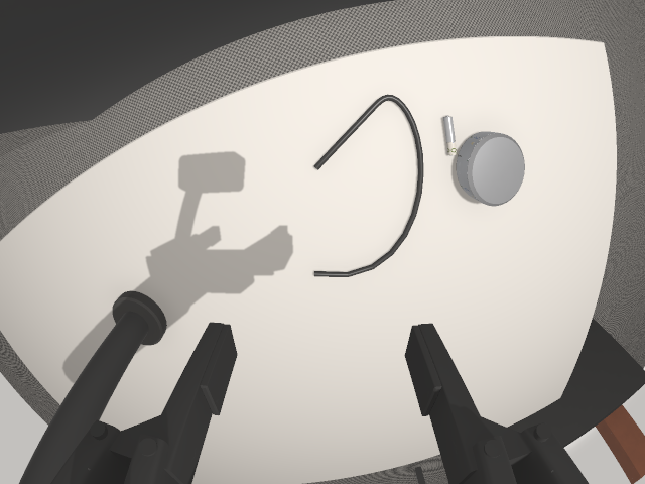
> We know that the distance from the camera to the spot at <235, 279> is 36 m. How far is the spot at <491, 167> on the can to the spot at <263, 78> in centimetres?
96.3 centimetres
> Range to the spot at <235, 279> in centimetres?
About 35.5 centimetres, going by the photo. Is 36 m a typo?
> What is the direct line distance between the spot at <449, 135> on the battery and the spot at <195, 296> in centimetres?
37.5 centimetres
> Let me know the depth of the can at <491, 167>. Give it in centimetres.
27.6 centimetres
